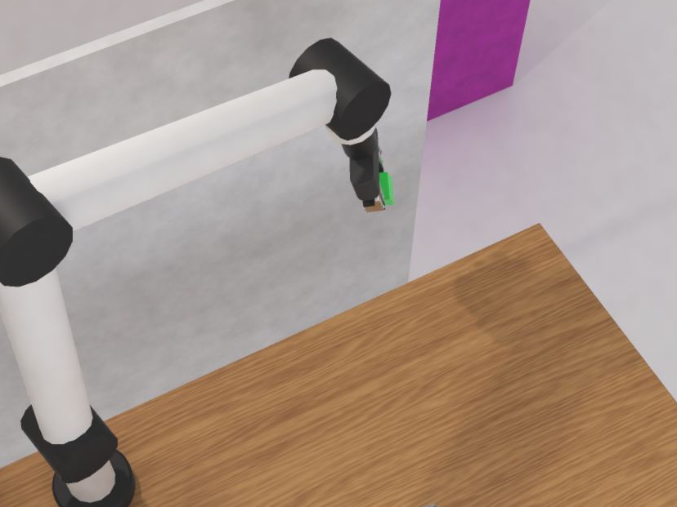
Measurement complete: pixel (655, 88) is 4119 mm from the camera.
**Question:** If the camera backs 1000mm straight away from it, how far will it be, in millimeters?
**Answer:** 5119mm

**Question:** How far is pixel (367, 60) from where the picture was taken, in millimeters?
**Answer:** 2409mm

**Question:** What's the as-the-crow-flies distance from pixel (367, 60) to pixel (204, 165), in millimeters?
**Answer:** 984mm

